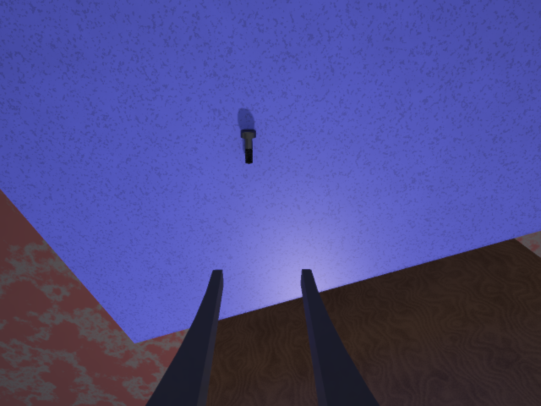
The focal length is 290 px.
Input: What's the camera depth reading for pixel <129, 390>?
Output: 214.3 centimetres.
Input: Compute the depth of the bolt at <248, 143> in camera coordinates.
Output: 41.6 centimetres.
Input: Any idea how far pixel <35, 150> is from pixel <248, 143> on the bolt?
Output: 32 centimetres.
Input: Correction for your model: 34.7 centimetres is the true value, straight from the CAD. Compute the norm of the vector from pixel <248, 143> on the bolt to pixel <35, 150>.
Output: 34.7 centimetres.
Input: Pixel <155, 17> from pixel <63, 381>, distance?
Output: 288.5 centimetres.
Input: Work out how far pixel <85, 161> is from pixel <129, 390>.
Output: 256 centimetres.
